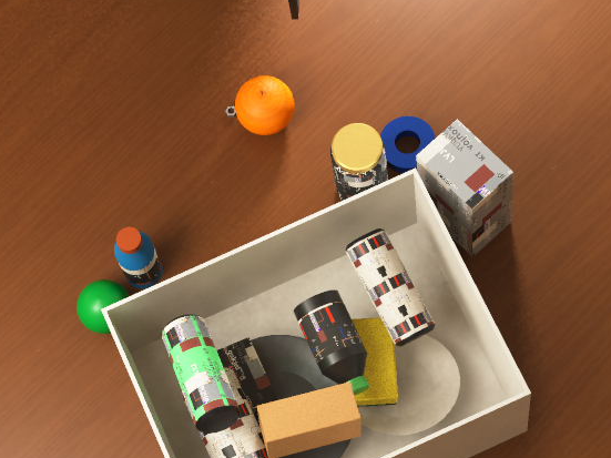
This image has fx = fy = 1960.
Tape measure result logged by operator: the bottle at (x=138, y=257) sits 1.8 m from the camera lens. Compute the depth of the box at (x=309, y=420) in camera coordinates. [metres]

1.69 m

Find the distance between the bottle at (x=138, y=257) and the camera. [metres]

1.8 m

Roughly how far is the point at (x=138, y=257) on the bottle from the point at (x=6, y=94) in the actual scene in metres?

0.26 m

